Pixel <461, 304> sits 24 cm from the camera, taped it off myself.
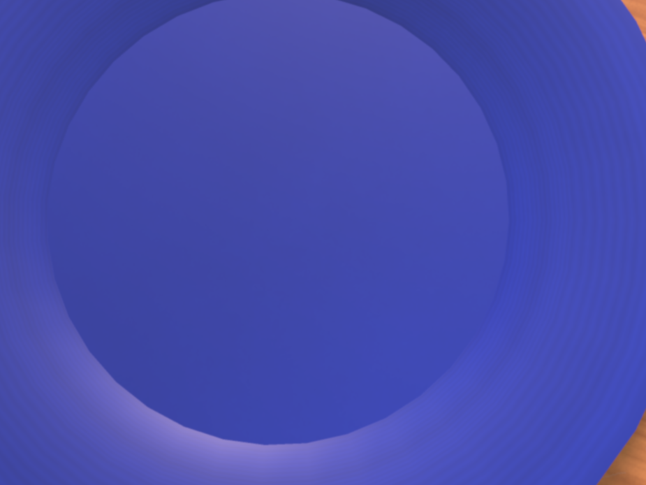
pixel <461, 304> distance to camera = 24 cm
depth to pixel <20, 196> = 24.4 cm
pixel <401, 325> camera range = 24 cm
